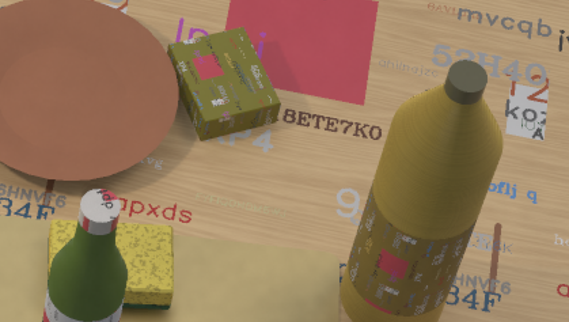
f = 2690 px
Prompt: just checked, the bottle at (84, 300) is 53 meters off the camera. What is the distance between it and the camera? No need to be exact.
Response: 53 meters can't be right. It looks like about 2 meters.

